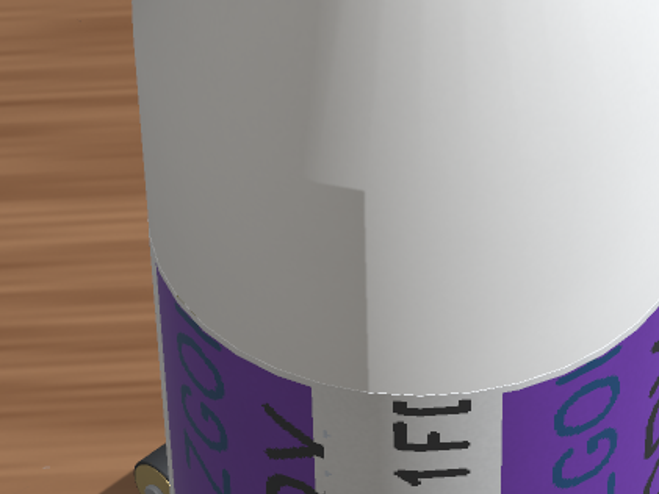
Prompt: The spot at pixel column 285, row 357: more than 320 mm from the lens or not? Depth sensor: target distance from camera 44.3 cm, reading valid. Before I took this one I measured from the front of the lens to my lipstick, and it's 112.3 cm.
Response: yep

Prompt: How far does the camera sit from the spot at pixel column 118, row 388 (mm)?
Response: 654 mm

